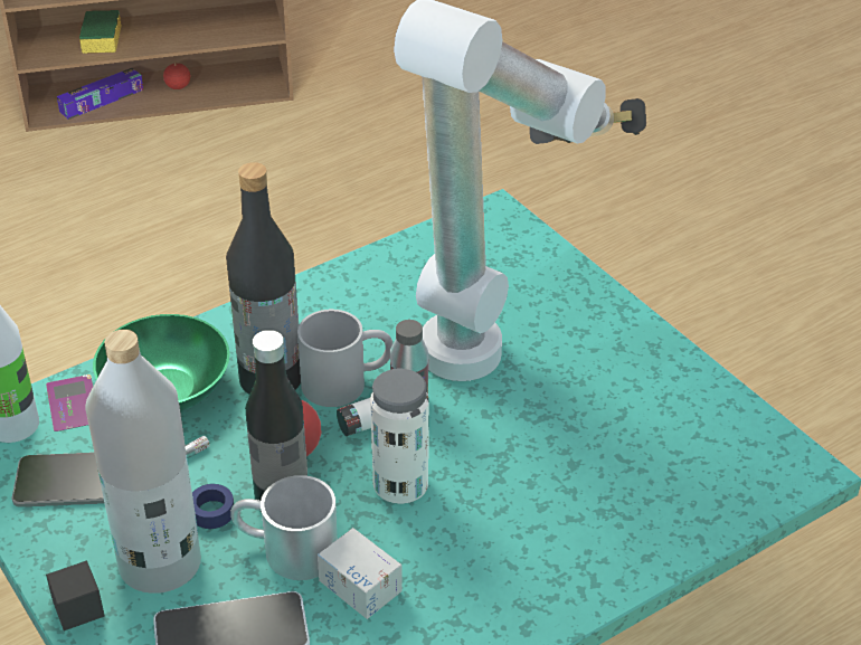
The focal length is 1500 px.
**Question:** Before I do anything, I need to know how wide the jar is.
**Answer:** I'd estimate 0.2 feet.

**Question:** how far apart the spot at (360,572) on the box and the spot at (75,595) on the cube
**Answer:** Straight line: 0.9 feet.

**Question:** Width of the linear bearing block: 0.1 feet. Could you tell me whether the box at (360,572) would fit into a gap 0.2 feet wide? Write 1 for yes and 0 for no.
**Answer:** 0

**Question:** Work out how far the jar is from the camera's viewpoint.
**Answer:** Estimated at 5.1 feet.

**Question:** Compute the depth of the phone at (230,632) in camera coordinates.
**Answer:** Roughly 4.9 feet.

